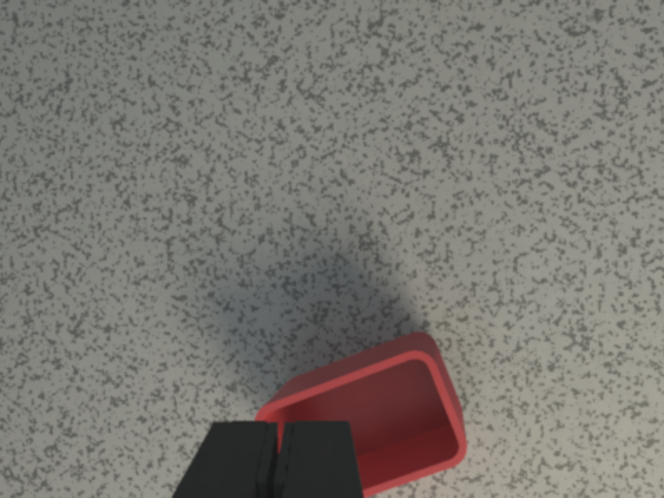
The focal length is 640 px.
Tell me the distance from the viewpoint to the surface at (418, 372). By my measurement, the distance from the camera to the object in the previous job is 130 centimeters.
36.8 centimeters
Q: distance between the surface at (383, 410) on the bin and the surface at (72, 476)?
20.3 centimeters
